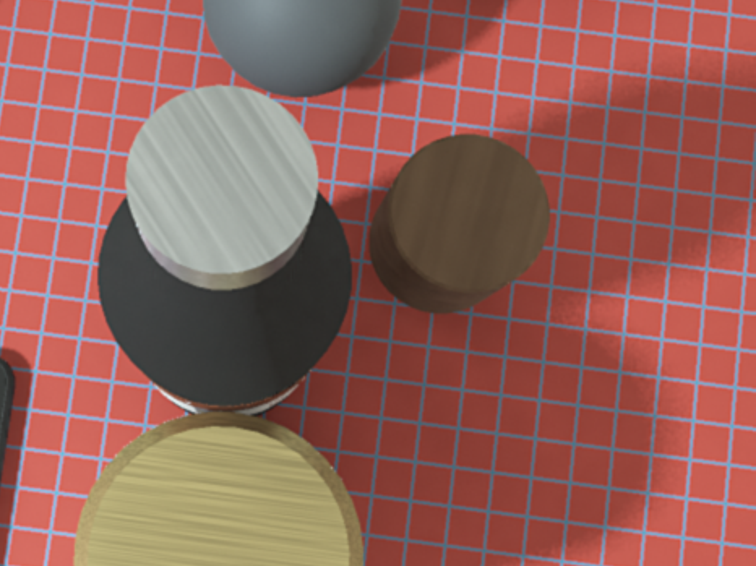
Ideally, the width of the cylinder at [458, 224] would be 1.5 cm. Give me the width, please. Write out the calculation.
Depth ≈ 36.2 cm
Edge pixels: (391, 185), (527, 267)
Span in pixels = √((527 - 391)² + (267 - 185)²) = 159 px
Focal length ≈ 1170 px
Actual span = depth × span in pixels / focal length = 36.2 × 159 / 1170 = 4.9 cm
